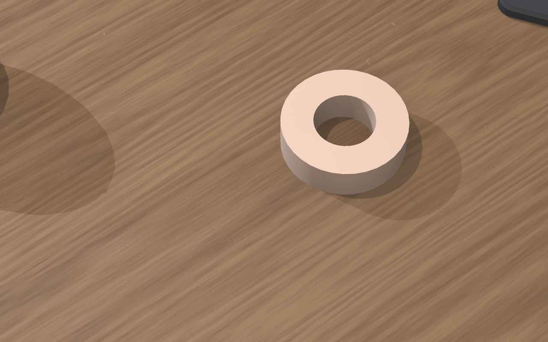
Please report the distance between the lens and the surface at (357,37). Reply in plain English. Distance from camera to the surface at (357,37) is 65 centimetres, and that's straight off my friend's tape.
It's 65 centimetres, as stated.
